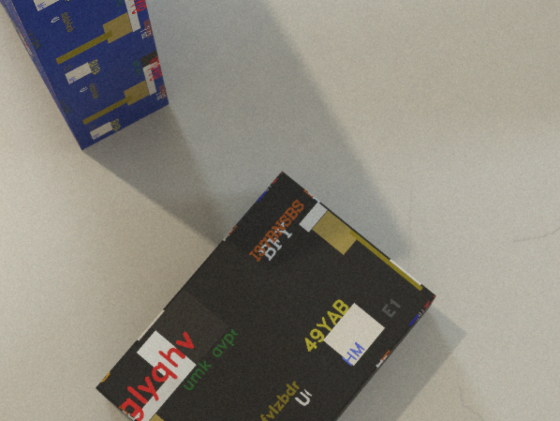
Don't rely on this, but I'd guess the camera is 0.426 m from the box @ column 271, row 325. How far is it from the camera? 0.478 m.
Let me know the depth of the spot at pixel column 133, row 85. 0.484 m.
